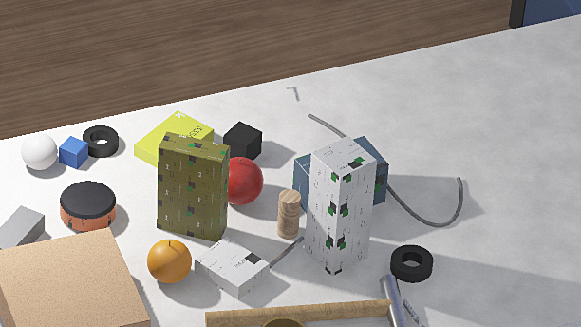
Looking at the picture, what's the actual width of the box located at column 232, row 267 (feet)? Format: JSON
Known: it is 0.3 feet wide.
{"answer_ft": 0.3}

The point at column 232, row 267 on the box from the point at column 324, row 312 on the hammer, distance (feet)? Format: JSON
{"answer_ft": 0.5}

